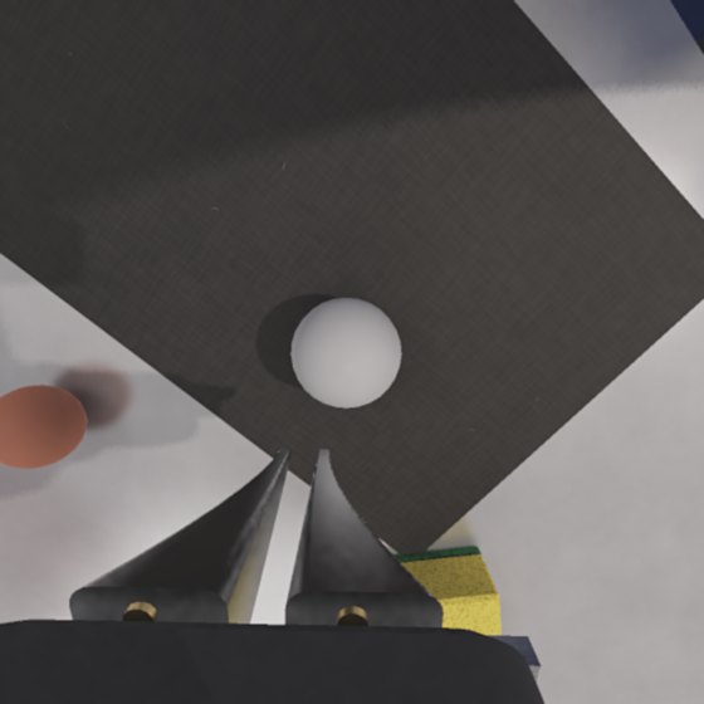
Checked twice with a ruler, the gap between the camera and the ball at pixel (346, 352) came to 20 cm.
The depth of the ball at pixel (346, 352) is 20 cm.
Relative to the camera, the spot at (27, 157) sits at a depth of 23.7 cm.
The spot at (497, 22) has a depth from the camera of 21.8 cm.
